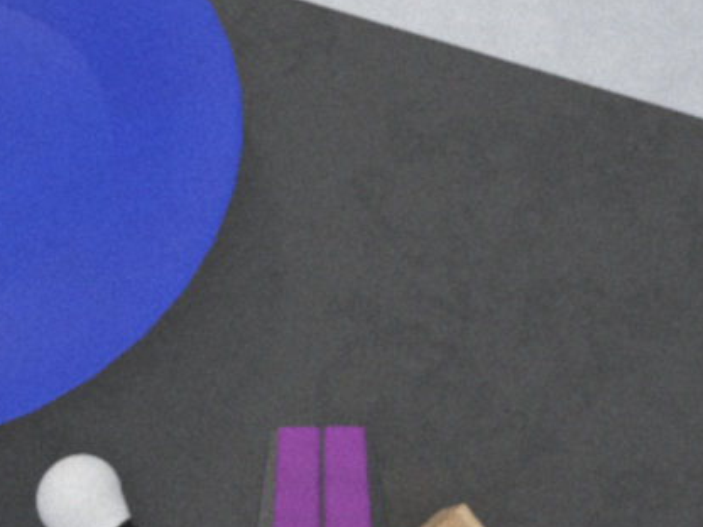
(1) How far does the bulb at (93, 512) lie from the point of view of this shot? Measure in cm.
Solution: about 24.1 cm
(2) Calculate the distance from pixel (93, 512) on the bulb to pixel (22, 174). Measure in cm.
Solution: about 13.1 cm
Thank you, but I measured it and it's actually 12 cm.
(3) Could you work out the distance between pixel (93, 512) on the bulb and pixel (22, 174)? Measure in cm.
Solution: 12 cm
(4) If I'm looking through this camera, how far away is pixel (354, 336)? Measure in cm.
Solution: about 27.1 cm
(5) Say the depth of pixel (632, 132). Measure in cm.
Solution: about 31.5 cm
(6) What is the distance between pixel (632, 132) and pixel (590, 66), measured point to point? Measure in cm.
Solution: about 81.7 cm
